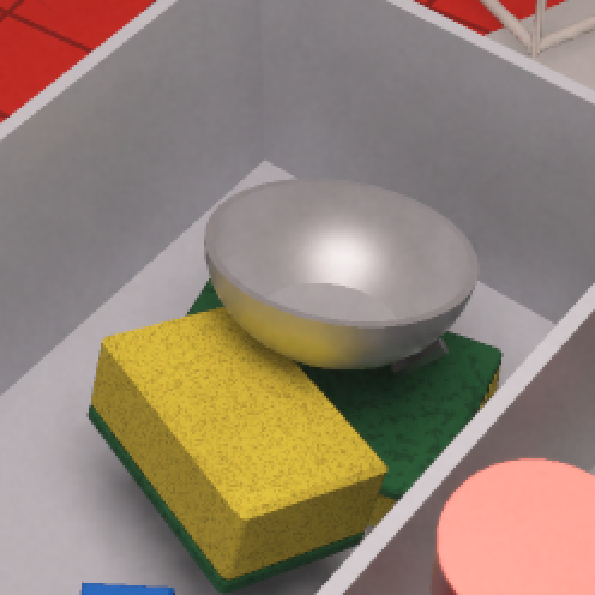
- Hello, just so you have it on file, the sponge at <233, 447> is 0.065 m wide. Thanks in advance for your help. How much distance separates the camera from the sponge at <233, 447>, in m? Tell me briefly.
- The camera sees the sponge at <233, 447> at a depth of 0.52 m.
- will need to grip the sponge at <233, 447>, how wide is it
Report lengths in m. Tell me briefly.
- The width of the sponge at <233, 447> is 0.065 m.
